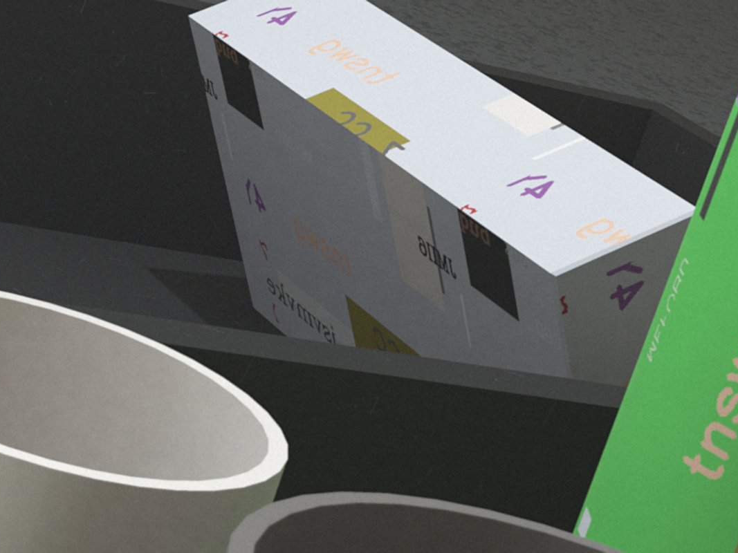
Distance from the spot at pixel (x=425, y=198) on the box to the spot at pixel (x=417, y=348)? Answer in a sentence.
It's about 2.2in.

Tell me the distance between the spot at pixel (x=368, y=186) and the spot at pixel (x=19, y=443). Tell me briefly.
approx 9.3in

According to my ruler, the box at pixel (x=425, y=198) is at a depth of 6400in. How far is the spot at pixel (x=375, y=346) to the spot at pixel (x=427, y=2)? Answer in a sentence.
They're about 29.7in apart.

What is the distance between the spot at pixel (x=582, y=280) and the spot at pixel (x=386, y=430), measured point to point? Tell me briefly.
Roughly 4.1in.

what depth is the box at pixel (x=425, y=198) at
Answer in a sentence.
About 25.8in, going by the photo. Is 6400in a typo?

